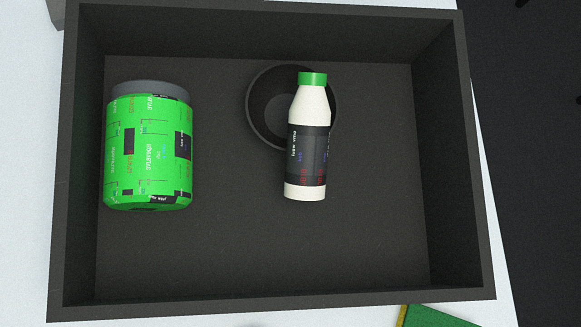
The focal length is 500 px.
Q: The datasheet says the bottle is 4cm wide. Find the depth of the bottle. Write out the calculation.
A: Physical span = 4.0 cm (from the question)
Opposite edges: (287, 135), (329, 138)
Apparent span = √((329 − 287)² + (138 − 135)²) = 42 px
Distance from the camera = focal length × physical span / apparent span = 500 × 4.0 / 42 = 47.6 cm
